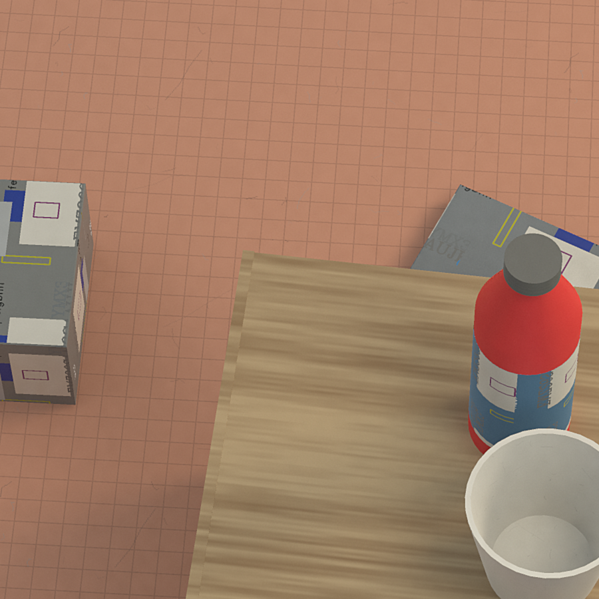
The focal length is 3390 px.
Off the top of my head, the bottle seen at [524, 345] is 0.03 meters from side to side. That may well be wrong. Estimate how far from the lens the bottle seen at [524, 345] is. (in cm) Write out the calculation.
Real size ≈ 5.6 cm
Edge pixels: (472, 341), (578, 348)
Size in the image = √((578 − 472)² + (348 − 341)²) = 106 px
Distance from the camera = focal length × real size ÷ size in the image = 3390 × 5.6 ÷ 106 = 179.1 cm
